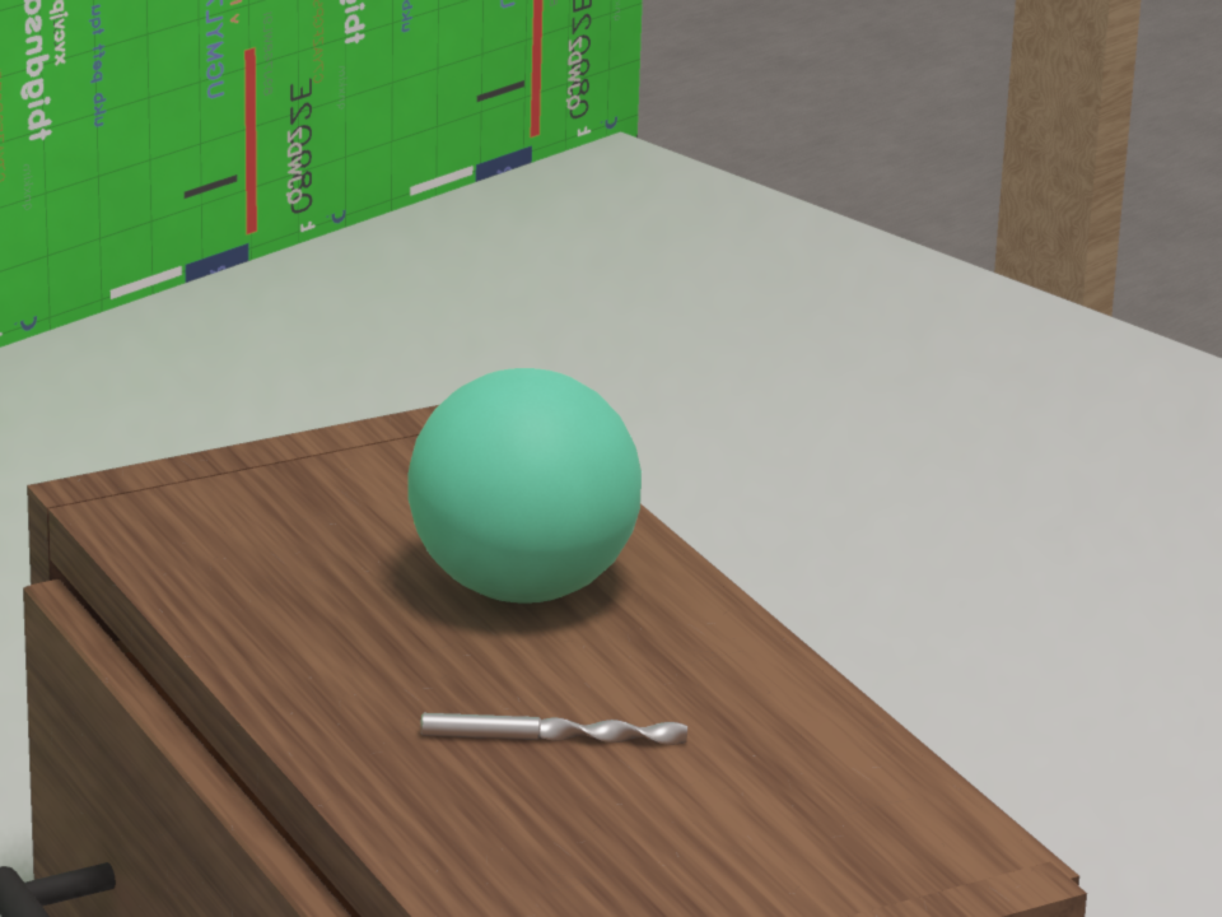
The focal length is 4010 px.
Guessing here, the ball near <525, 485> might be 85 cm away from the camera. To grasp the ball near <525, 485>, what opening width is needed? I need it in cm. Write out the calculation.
Depth ≈ 112.9 cm
Opposite edges: (442, 402), (607, 567)
Size in the image = √((607 - 442)² + (567 - 402)²) = 233 px
Actual size = depth · size in the image / focal length = 112.9 · 233 / 4010 = 6.6 cm
